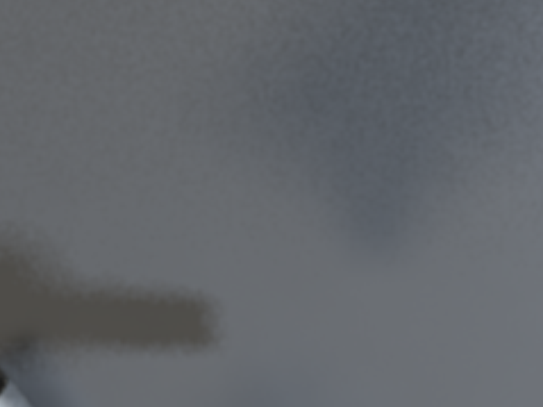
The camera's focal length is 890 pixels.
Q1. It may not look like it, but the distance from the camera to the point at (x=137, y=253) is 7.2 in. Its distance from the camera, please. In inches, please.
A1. 7.2 in

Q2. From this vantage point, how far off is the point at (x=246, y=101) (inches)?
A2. about 6.5 in

